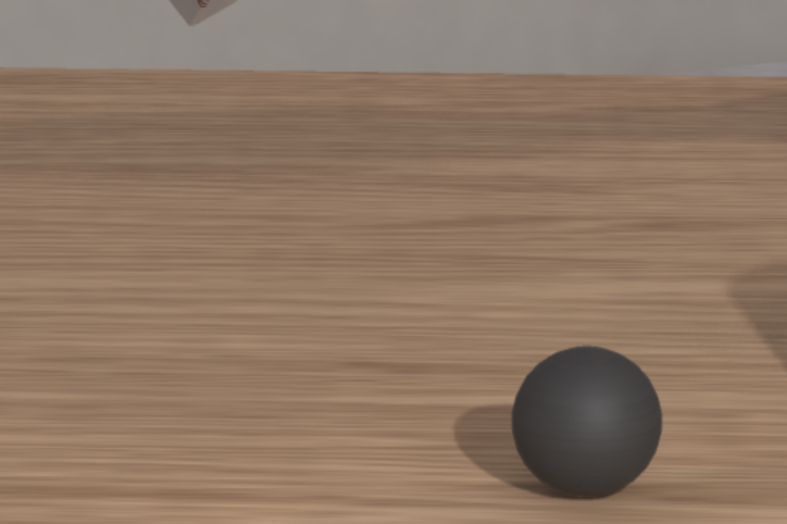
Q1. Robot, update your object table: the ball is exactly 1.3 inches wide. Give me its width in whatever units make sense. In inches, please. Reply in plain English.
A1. 1.3 inches

